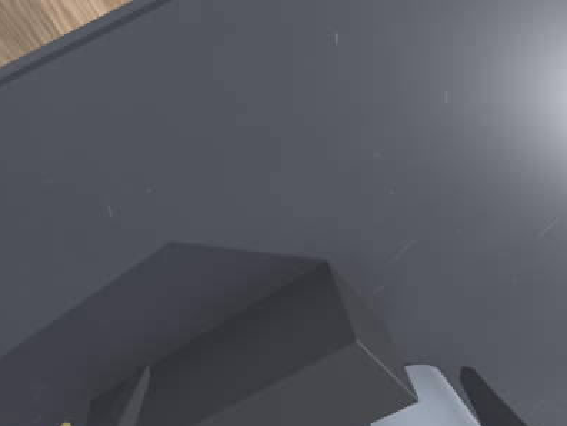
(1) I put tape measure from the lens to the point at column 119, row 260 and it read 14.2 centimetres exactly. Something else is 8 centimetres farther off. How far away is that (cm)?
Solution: 22.2 centimetres
